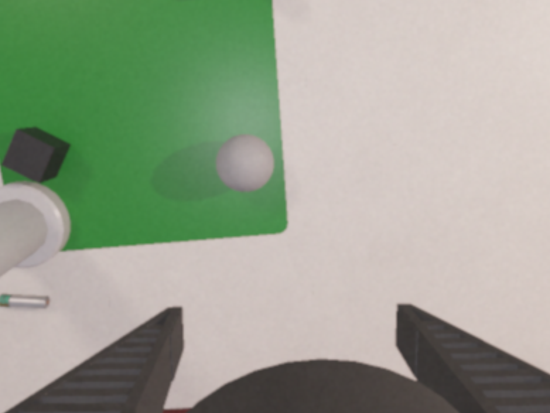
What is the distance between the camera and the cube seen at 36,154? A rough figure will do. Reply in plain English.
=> 41cm.
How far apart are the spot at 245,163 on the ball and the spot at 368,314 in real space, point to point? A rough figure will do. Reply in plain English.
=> I'd say 23cm.
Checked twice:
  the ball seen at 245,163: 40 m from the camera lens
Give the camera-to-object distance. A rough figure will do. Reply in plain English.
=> Roughly 40cm. The 40 m figure must have the wrong number or unit.
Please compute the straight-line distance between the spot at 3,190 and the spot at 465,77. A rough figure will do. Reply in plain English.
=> roughly 48cm
